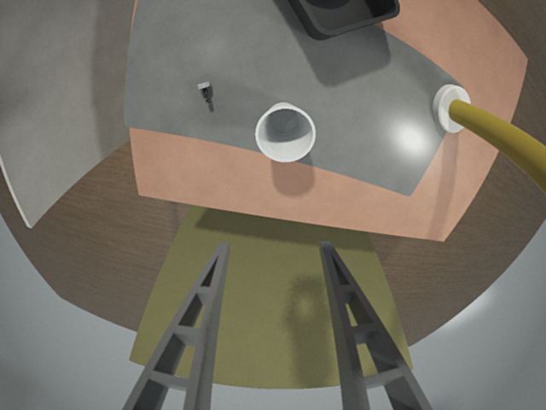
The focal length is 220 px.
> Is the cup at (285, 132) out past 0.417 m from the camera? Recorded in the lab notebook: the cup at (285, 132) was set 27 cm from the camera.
No.
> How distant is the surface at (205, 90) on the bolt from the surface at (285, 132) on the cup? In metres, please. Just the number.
0.116
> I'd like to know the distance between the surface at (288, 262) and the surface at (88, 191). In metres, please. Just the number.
1.369
